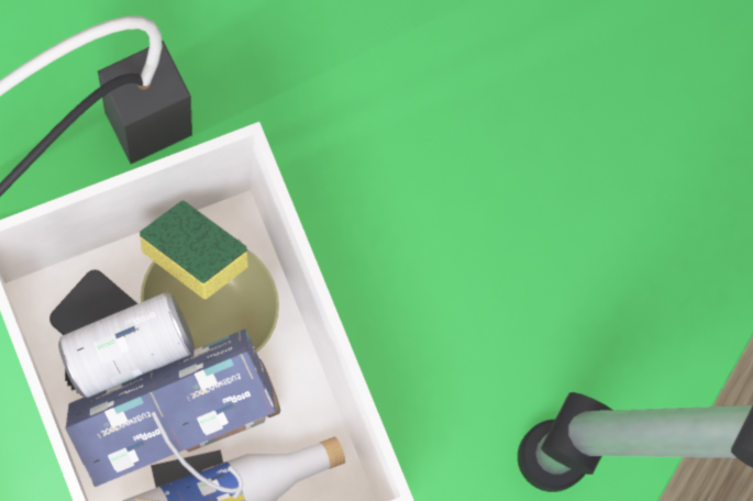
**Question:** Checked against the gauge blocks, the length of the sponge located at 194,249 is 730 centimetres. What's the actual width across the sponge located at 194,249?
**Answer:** 7 centimetres

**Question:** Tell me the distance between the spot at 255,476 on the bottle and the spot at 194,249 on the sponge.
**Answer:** 24 centimetres

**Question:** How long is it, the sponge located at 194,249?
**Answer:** It looks closer to 10 centimetres, so I'd double-check that 730 centimetres.

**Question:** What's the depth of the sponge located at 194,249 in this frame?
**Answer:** 217 centimetres

